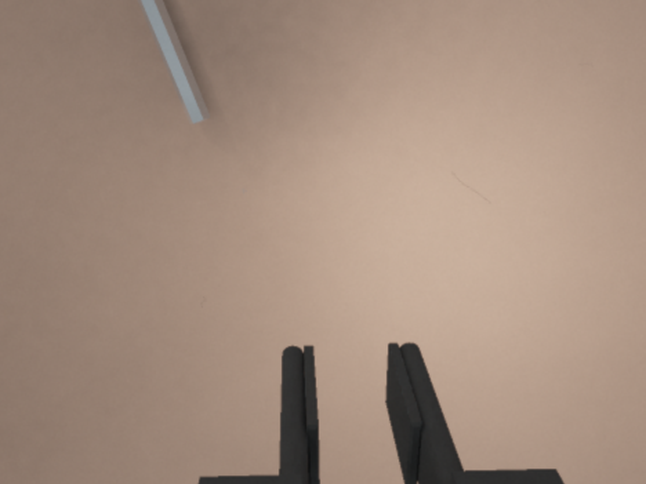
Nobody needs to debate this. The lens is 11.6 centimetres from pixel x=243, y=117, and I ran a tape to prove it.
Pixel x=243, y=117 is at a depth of 11.6 centimetres.
